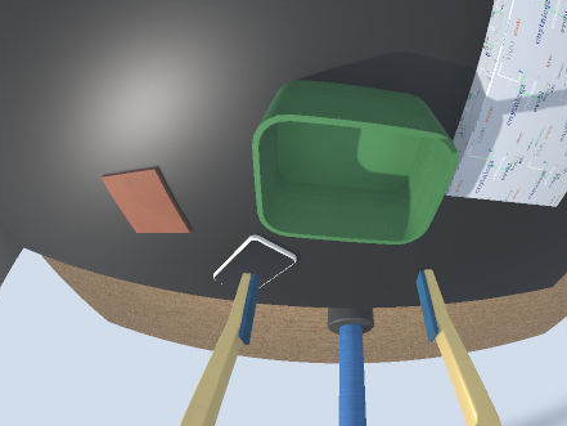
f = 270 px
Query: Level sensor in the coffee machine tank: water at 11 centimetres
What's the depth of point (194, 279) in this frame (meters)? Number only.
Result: 0.464
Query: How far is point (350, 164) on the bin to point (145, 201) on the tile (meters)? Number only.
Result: 0.26
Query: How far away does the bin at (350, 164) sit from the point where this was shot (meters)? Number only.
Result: 0.249
